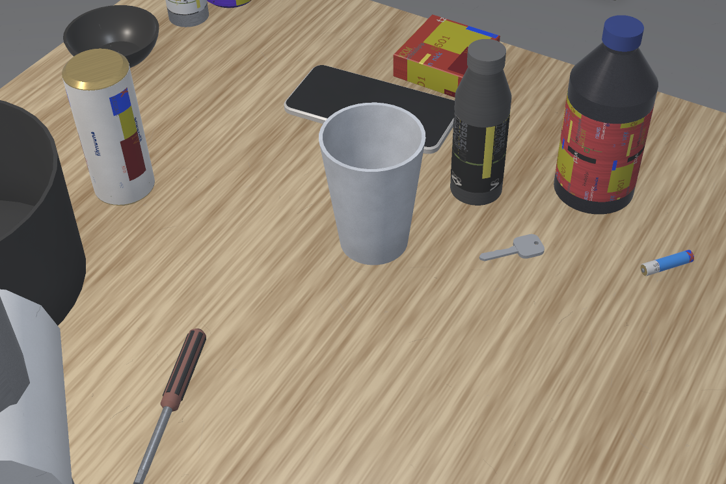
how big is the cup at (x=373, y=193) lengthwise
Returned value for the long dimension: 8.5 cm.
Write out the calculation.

Real size ≈ 8.5 cm (as stated)
No estimate is needed, so the answer is 8.5 cm.
